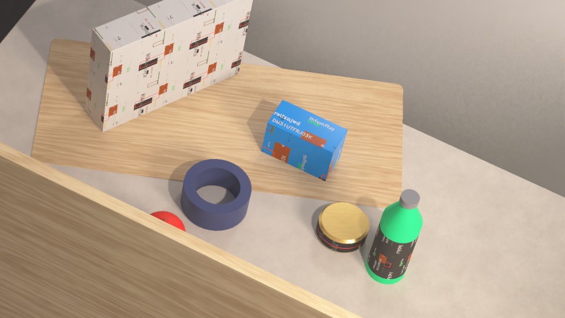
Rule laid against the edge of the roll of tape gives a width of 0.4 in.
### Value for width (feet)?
About 0.4 feet, going by the photo. Is 0.4 in a typo?

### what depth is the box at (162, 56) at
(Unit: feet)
around 9.2 feet

